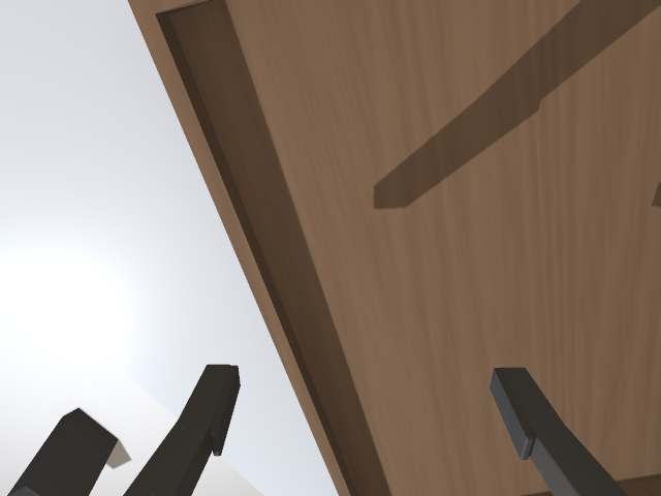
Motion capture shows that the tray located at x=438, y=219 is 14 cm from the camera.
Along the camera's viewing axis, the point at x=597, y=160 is 13.1 cm out.
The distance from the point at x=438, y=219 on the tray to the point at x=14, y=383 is 134.6 cm.
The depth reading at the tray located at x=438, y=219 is 14 cm.
